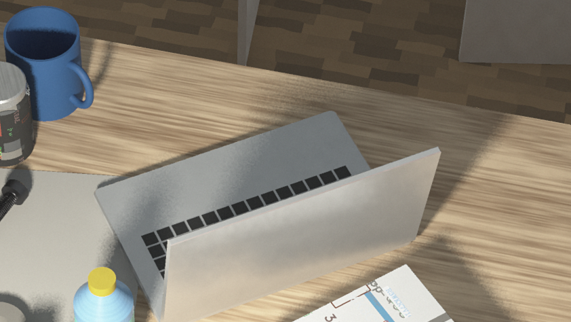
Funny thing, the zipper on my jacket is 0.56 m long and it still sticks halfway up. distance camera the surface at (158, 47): 3.47 m.
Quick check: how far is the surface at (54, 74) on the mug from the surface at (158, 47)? 1 m.
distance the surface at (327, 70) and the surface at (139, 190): 1.04 m.
